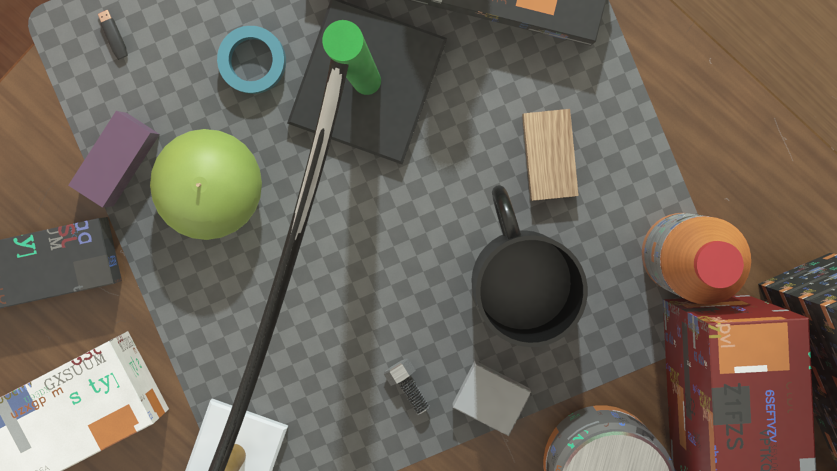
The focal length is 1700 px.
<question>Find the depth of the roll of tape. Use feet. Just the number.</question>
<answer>4</answer>
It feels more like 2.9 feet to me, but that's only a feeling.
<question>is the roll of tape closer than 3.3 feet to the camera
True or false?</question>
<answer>false</answer>
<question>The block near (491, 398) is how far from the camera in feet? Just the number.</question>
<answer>4.1</answer>
